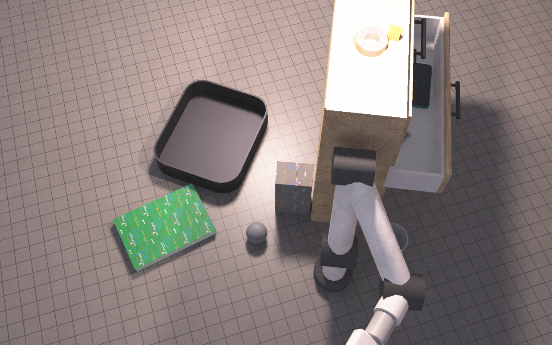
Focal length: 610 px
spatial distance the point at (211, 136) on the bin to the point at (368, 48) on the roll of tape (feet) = 2.3
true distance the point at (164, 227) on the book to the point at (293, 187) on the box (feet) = 1.2
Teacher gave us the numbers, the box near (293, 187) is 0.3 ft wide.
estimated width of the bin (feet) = 0.9
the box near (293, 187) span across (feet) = 0.3
